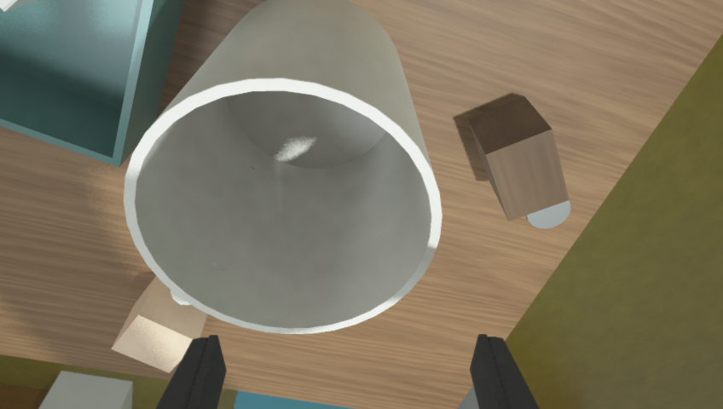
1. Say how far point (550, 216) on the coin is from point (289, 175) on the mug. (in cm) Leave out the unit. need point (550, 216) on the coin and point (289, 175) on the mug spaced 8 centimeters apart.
16
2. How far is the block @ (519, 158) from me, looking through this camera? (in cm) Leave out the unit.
21
